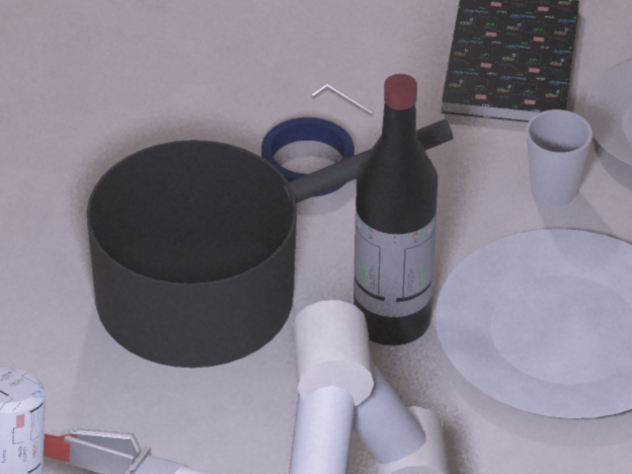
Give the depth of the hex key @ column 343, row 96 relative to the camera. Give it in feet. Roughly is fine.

9 ft.

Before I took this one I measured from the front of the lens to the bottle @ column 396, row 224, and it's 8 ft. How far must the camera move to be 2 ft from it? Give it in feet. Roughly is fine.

6 ft.

